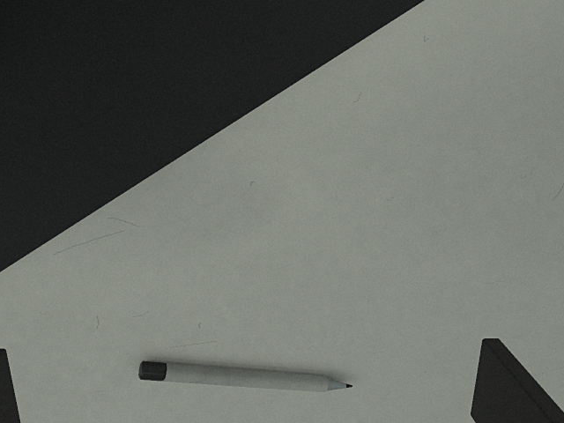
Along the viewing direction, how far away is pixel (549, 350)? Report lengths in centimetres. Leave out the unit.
36.1

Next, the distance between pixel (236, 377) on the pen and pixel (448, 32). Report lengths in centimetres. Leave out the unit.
21.4

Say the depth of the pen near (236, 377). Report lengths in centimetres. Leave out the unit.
29.3

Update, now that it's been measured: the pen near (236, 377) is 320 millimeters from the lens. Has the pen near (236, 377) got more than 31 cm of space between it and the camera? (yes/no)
yes

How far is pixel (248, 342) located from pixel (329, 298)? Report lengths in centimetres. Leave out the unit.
5.9

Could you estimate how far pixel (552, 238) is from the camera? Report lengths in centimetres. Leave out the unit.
30.5

